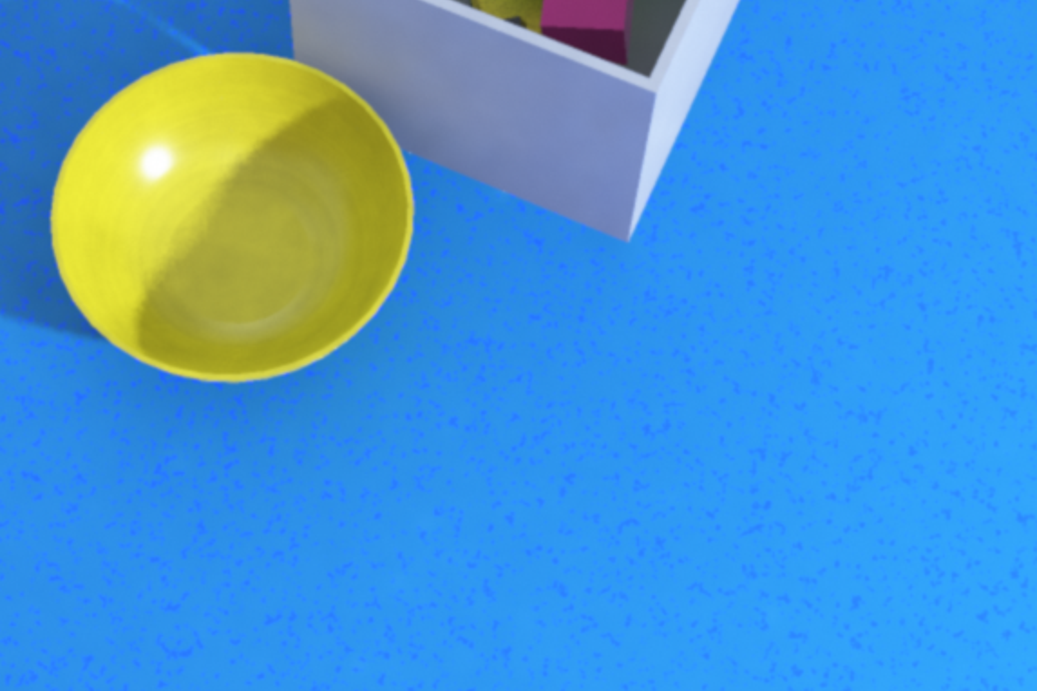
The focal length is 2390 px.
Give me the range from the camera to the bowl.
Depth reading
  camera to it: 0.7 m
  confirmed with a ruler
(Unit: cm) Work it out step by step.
Depth: about 70.0 cm (as stated)
So the depth is 70.0 cm.
